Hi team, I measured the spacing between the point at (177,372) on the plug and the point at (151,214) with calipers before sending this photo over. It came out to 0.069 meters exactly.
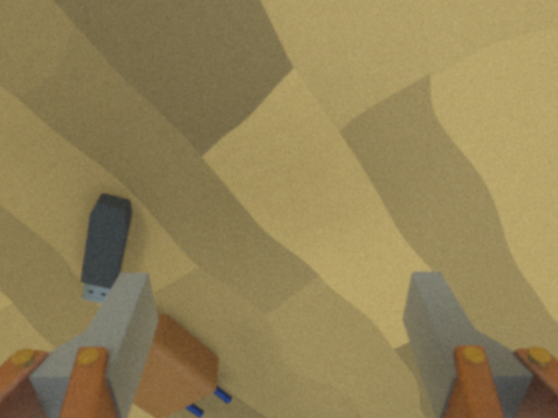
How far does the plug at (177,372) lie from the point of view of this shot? 0.187 meters from the camera.
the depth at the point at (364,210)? Depth: 0.172 meters.
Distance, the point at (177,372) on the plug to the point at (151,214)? You said it's 0.069 meters.
